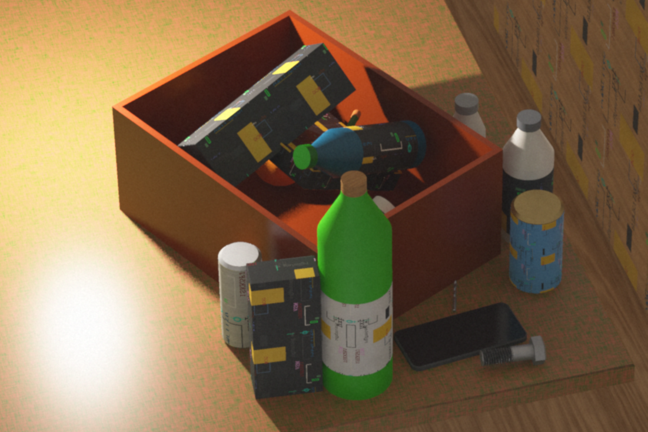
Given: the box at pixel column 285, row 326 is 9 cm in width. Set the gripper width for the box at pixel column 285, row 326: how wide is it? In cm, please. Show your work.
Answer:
Actual size ~ 9.0 cm (your figure)
No estimate is needed, so the answer is 9.0 cm.
